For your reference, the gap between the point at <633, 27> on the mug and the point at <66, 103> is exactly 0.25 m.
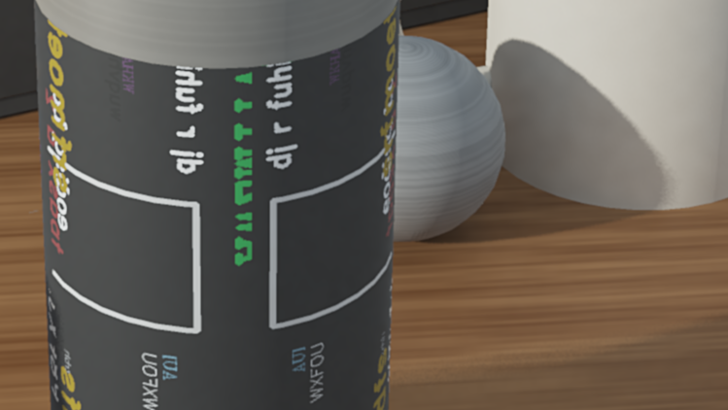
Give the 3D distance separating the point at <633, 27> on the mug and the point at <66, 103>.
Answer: 0.25 m
